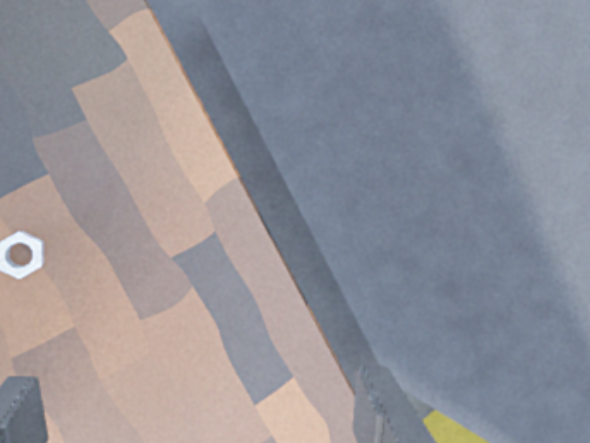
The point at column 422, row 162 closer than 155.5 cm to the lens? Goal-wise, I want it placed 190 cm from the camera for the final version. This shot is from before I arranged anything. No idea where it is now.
yes
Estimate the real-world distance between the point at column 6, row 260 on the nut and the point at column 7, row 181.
3.3 cm
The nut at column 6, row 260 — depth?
15.7 cm
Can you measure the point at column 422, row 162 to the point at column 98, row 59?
54.8 cm
